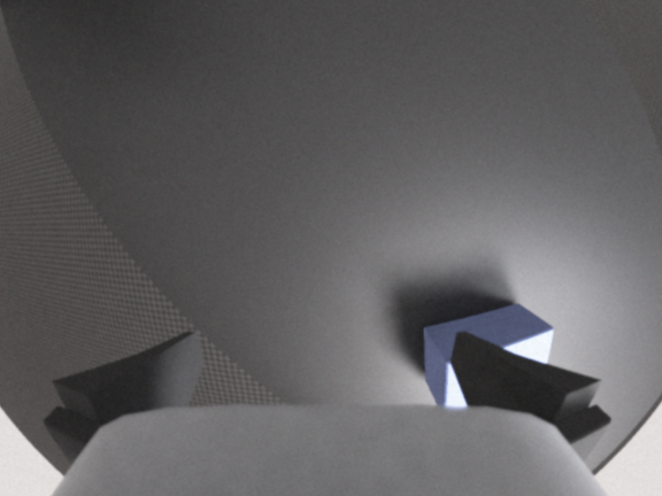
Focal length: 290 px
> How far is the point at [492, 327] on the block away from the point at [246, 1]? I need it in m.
0.348 m.
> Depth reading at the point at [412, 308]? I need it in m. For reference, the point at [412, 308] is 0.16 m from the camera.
0.16 m.
